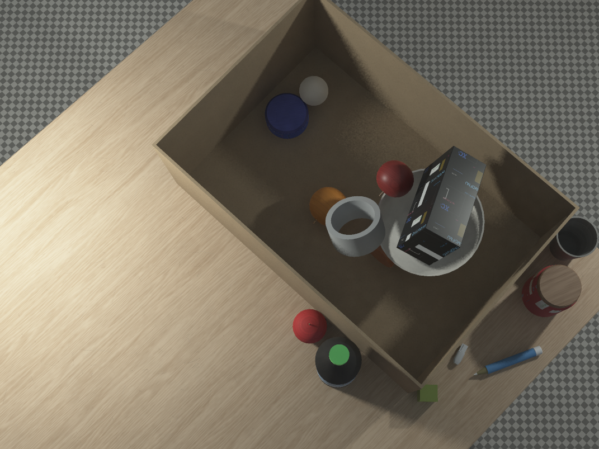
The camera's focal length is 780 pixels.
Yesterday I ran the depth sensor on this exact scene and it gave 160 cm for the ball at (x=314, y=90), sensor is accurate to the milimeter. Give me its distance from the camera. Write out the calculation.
Depth = 160.0 cm (your figure)
There's nothing to calculate: the depth is 160.0 cm.
